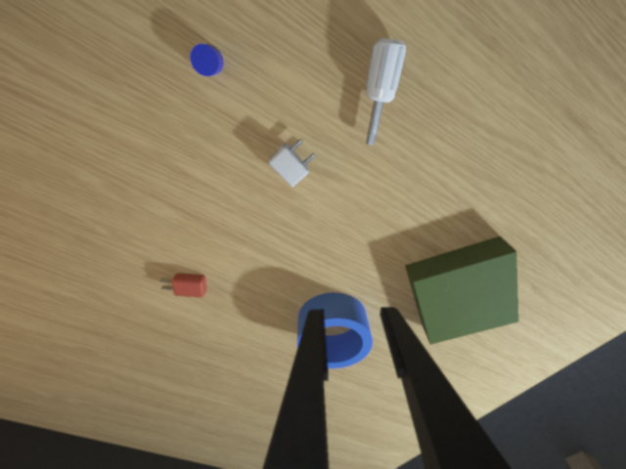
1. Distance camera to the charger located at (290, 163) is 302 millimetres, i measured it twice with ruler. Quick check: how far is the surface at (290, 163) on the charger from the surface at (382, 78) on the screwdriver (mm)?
I get 115 millimetres.
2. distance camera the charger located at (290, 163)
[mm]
No need to estimate: it's 302 millimetres.
